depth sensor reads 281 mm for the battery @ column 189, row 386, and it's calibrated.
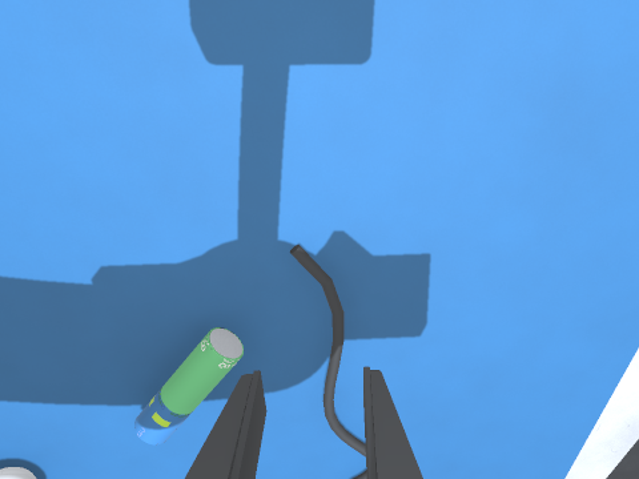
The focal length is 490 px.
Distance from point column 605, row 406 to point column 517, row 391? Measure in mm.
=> 65
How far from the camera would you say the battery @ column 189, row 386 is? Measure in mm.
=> 281
